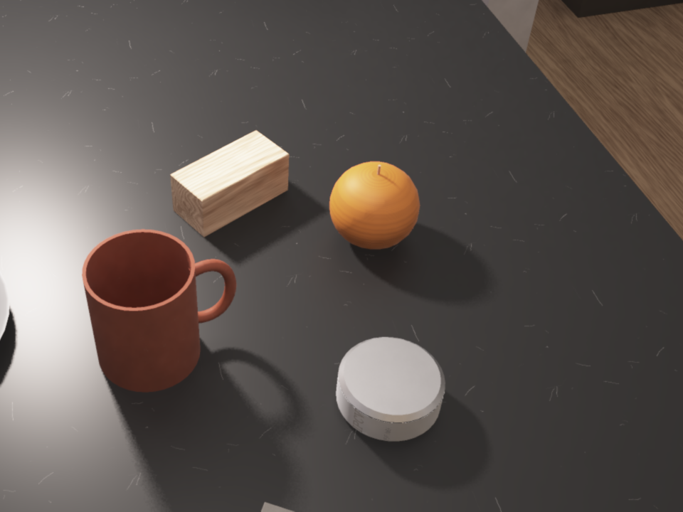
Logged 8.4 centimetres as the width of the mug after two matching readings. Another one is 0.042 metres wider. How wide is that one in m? 0.126 metres.
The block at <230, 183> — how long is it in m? Around 0.096 metres.
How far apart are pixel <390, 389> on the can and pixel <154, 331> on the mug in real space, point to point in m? Around 0.148 metres.
